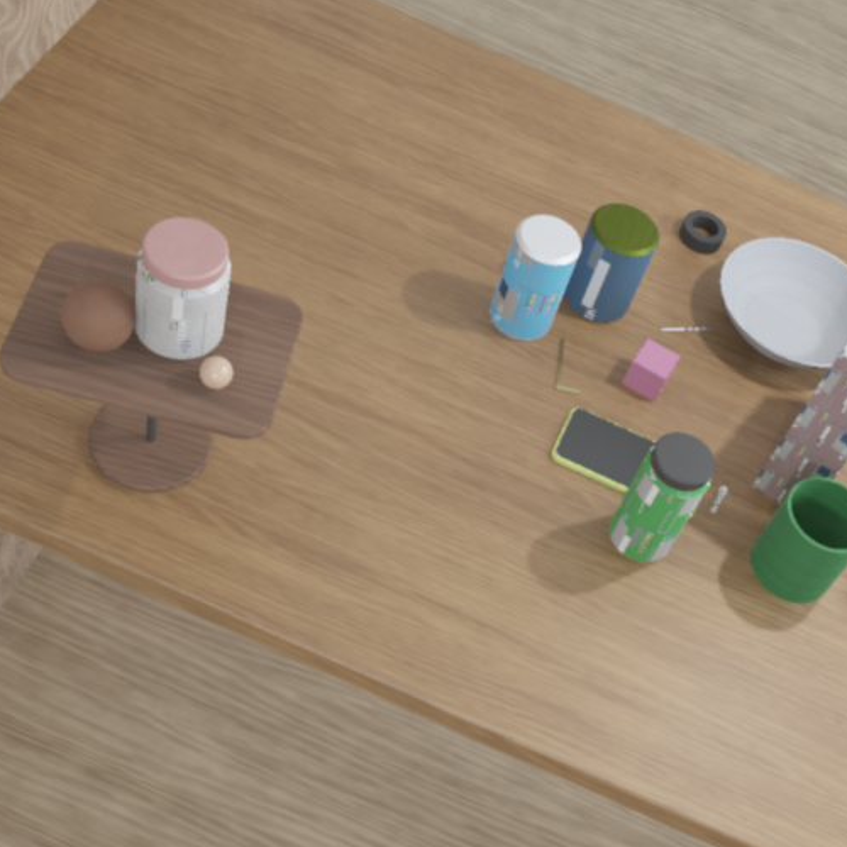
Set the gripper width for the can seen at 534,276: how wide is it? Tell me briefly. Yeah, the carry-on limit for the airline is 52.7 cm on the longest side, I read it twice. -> The can seen at 534,276 has a width of 6.4 cm.
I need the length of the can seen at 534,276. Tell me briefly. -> Along its longest axis, the can seen at 534,276 measures 13 cm.
